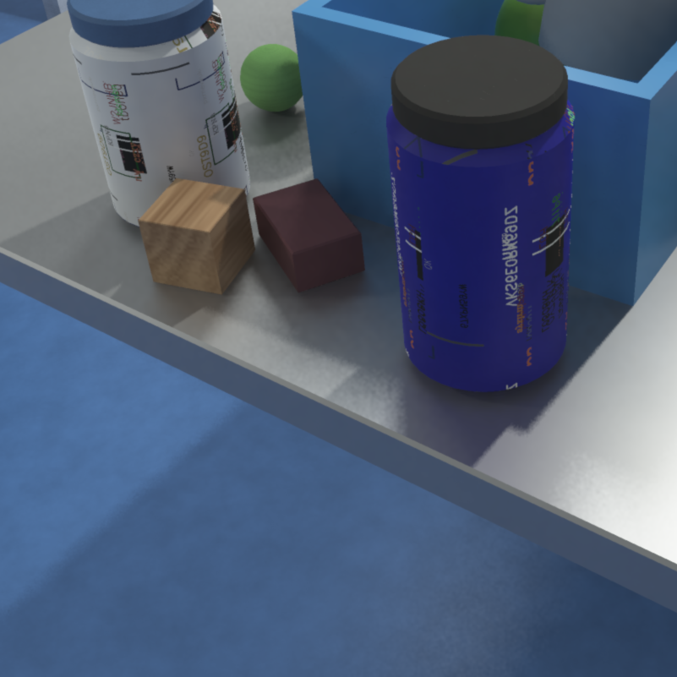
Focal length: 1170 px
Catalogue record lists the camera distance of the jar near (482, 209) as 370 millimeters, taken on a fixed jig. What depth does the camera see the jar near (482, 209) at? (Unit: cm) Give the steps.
Distance from the camera = 37.0 cm (your figure)
Answer: 37.0 cm
